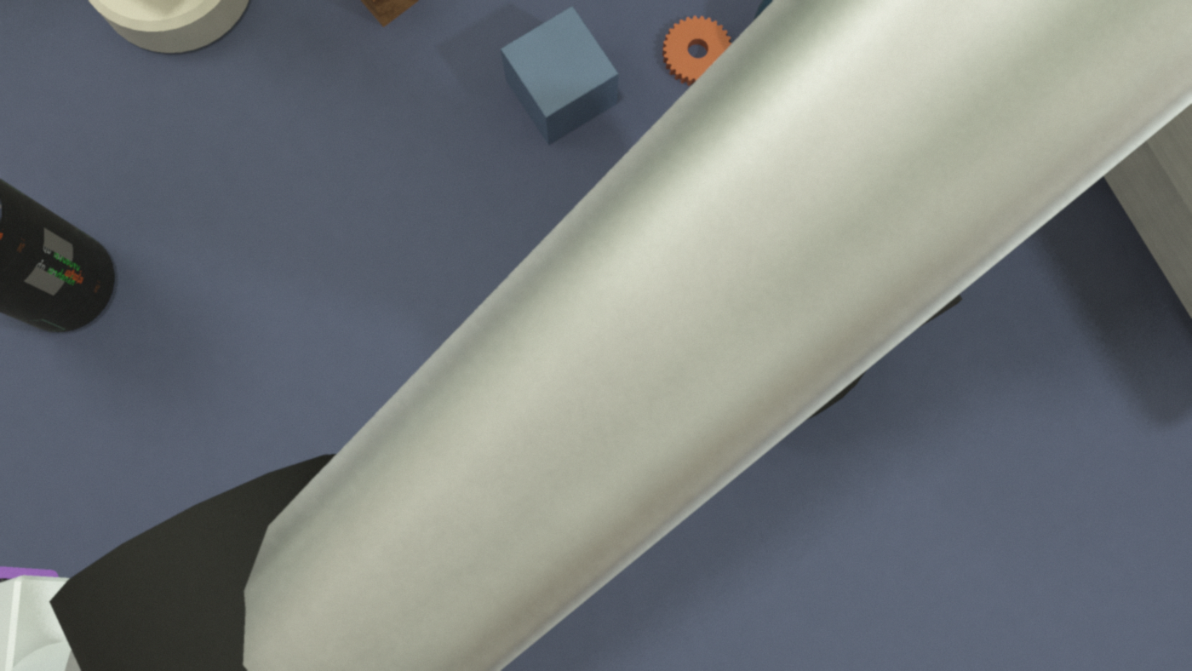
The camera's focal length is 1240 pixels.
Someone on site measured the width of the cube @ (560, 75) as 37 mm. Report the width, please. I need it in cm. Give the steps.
Actual size ≈ 3.7 cm, as given
Answer: 3.7 cm
